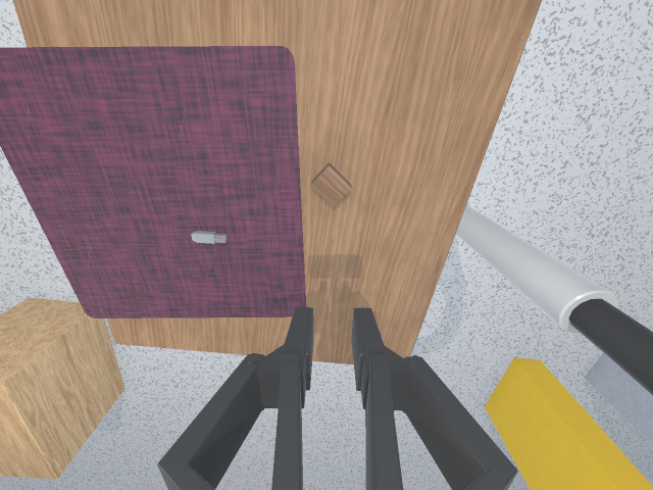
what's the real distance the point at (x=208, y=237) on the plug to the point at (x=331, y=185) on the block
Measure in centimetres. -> 19.4
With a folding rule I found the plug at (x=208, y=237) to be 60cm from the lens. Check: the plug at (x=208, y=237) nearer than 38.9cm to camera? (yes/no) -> No.
